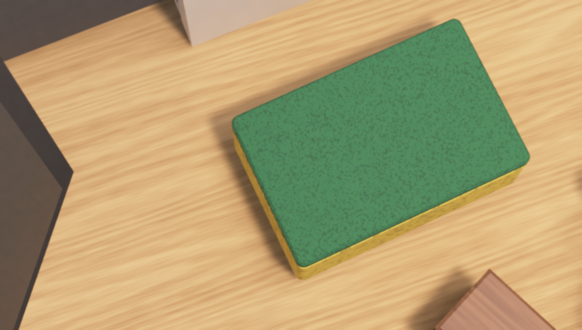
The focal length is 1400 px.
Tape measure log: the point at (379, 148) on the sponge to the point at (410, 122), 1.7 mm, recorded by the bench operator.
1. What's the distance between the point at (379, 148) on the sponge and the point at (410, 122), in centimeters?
That 1.7 mm doesn't fit this picture. I'd estimate 1.7 cm.
